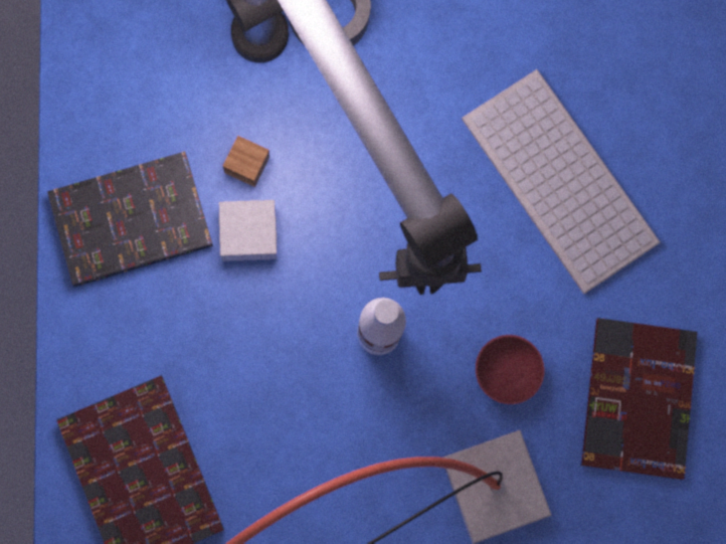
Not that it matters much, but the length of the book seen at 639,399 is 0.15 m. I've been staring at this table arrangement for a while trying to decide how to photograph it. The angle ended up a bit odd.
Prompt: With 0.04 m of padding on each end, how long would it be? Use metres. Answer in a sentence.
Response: That would be 0.23 m.

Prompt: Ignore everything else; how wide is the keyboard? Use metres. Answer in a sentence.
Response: The span of the keyboard from edge to edge is 0.09 m.

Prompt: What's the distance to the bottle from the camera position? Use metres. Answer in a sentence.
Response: The camera sees the bottle at a depth of 1.53 m.

